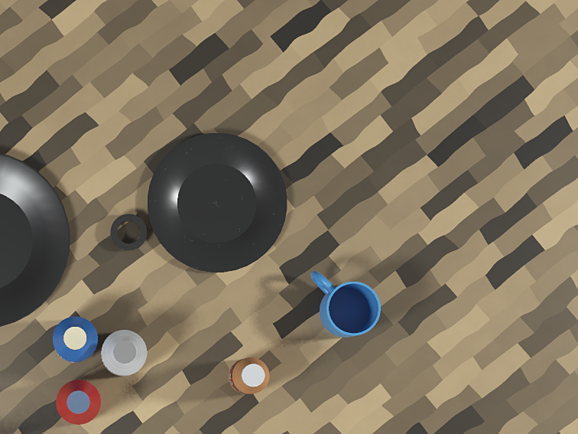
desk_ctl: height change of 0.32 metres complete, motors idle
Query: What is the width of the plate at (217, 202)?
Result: 0.19 metres
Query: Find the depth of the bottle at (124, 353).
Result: 2.9 metres
